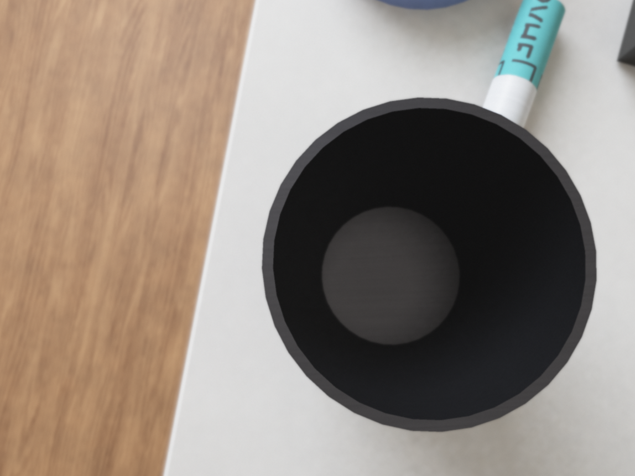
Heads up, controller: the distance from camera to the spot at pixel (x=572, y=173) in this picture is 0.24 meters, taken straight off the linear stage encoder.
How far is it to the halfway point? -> 0.12 meters
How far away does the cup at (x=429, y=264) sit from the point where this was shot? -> Approximately 0.232 meters
